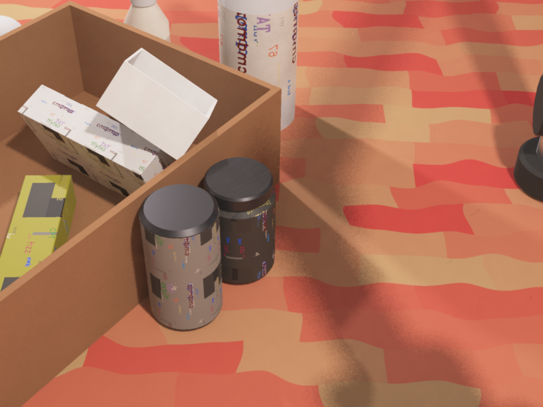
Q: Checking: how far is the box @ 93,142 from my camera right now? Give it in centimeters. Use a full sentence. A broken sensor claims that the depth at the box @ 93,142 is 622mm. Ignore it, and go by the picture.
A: The camera sees the box @ 93,142 at a depth of 80.9 centimetres.
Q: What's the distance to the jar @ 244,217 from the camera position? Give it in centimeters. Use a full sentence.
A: The camera is separated from the jar @ 244,217 by 72.8 centimetres.
